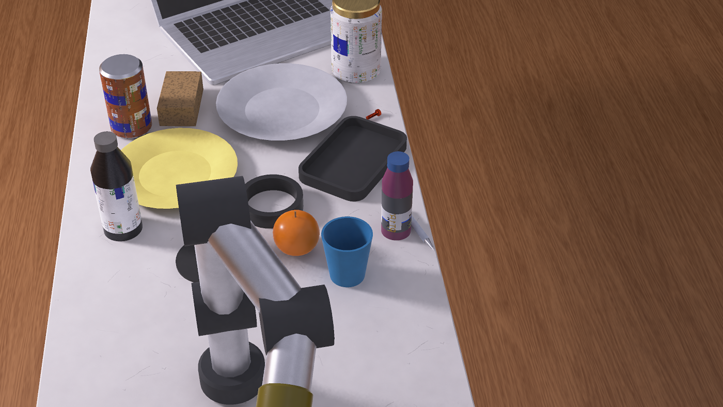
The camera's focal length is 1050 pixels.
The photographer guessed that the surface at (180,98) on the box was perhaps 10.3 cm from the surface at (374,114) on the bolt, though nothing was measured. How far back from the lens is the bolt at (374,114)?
171.4 cm.
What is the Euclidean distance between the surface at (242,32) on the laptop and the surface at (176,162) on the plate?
36.7 cm.
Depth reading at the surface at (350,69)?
176.7 cm.
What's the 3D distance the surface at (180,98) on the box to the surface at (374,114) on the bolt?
31.4 cm.
